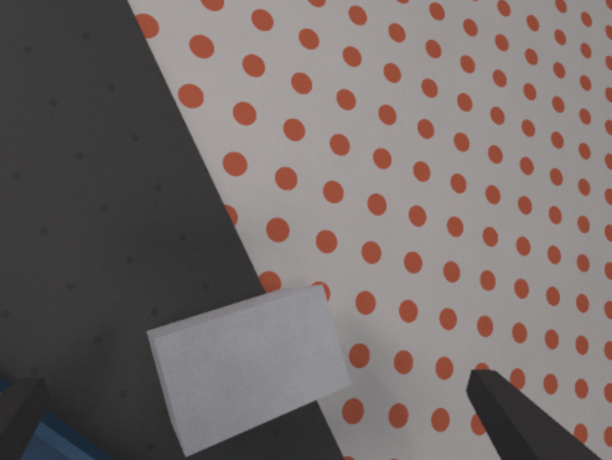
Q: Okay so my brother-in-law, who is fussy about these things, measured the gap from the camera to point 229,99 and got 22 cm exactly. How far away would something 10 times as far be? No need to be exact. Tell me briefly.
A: That comes to 220 cm.
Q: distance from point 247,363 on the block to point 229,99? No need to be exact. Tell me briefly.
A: Measured in 3D, the distance from point 247,363 on the block to point 229,99 is 14 cm.
